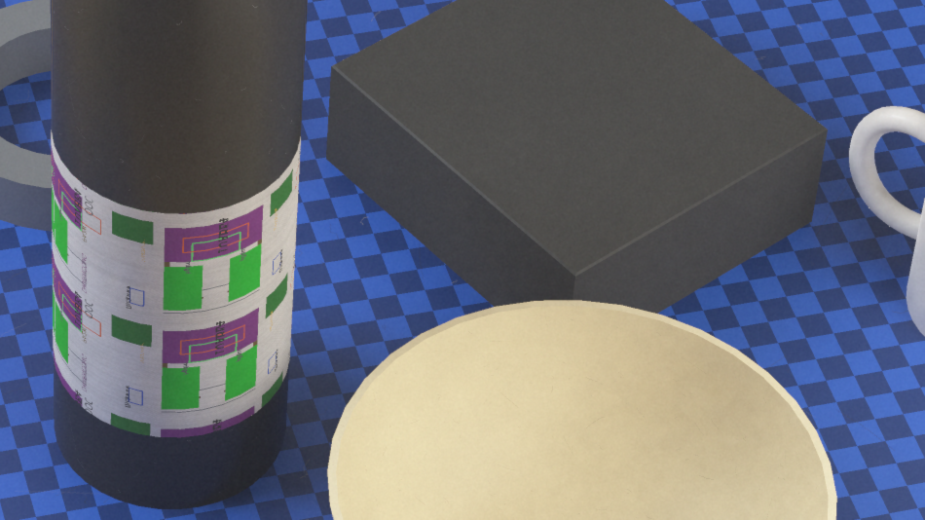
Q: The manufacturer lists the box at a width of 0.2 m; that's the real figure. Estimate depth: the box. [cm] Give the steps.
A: Physical size = 20.0 cm, as given
Edge pixels: (414, 22), (727, 270)
Size in pixels = sqrt((727 - 414)^2 + (270 - 22)^2) = 399 px
Focal length: about 4070 px
Distance from the camera = focal length * physical size / size in pixels = 4070 * 20.0 / 399 = 204.0 cm
